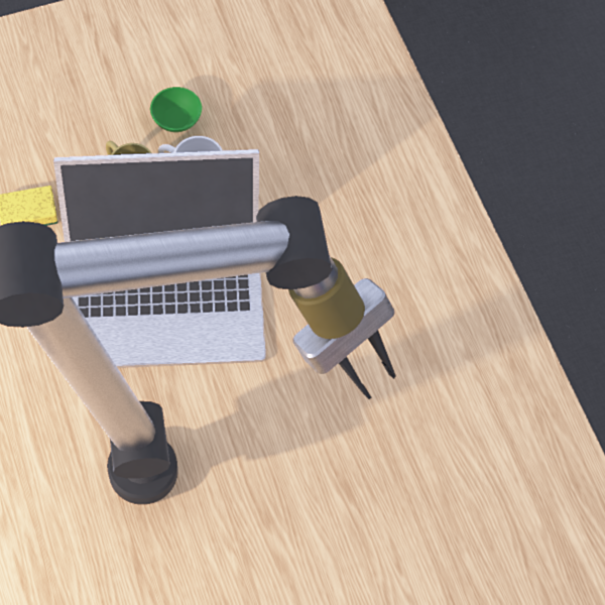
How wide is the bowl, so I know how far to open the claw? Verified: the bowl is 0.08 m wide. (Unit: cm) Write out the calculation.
Actual span = 8.0 cm (your figure)
No estimate is needed, so the answer is 8.0 cm.
